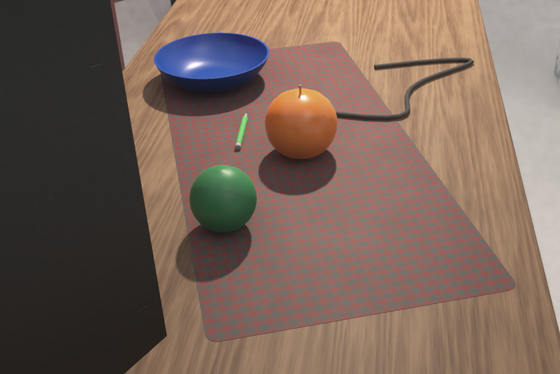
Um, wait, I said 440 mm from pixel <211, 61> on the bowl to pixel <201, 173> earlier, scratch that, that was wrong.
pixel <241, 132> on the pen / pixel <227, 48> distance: 230 mm
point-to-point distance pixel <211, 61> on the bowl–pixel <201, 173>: 392 mm
